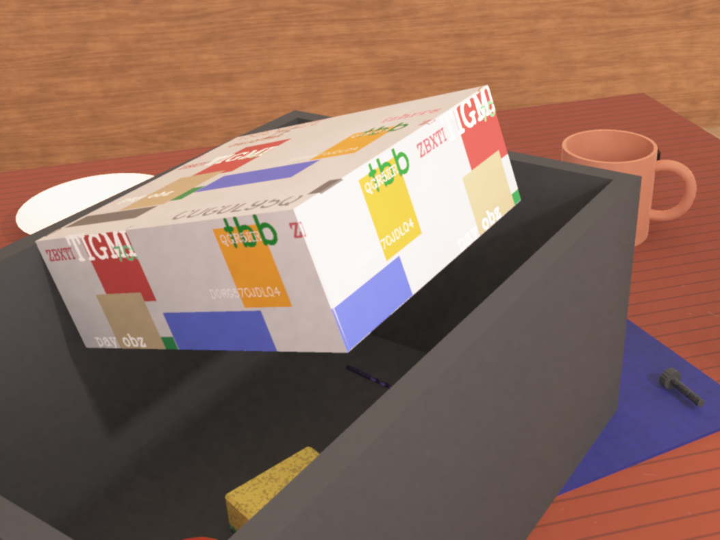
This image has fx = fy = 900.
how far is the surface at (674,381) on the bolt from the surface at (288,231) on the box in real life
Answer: roughly 35.9 cm
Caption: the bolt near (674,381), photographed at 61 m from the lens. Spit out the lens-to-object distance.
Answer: About 61 cm, going by the photo. Is 61 m a typo?
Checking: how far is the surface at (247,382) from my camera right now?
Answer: roughly 64.7 cm
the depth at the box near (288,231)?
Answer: roughly 36.4 cm
